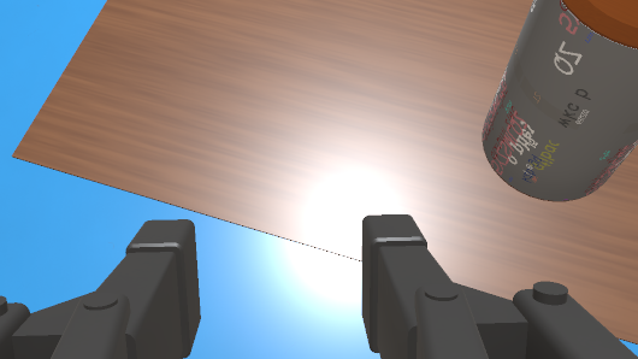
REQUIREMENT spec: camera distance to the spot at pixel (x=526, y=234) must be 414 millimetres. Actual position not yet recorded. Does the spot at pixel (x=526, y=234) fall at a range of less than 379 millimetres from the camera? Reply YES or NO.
YES
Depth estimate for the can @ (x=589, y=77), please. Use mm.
Roughly 228 millimetres
